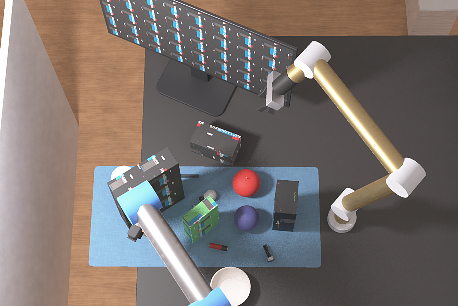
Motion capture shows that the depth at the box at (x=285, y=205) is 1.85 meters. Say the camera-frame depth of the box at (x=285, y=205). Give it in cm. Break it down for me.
Distance = 185.0 cm (from the question)
So the depth is 185.0 cm.
